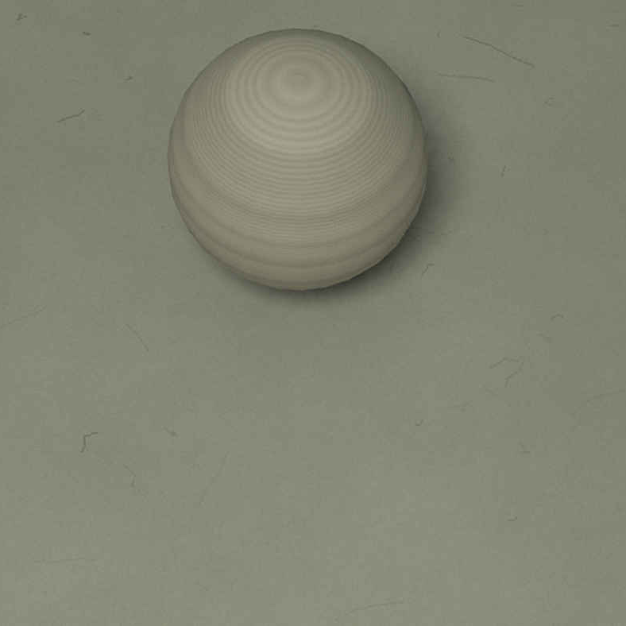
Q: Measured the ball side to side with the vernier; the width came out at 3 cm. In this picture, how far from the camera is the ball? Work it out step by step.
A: Real span ~ 3.0 cm (as stated)
Endpoints: (168, 159), (426, 159)
Span in the image = 426 - 168 = 258 px
Focal length ~ 1940 px
Distance = focal length * real span / span in the image = 1940 * 3.0 / 258 = 22.6 cm
